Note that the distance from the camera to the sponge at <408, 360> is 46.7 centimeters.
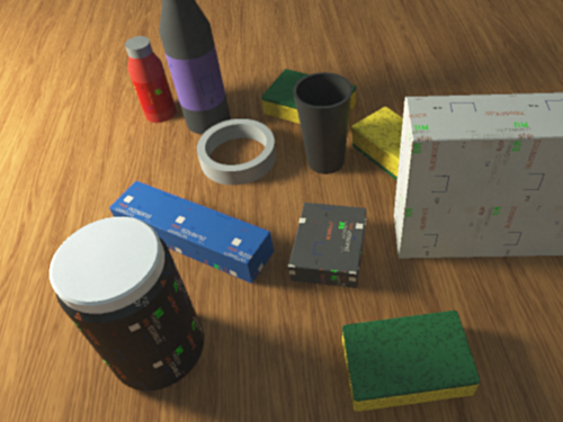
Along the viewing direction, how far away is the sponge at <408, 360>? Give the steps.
Distance ~ 46.7 cm (from the question)
No estimate is needed, so the answer is 46.7 cm.
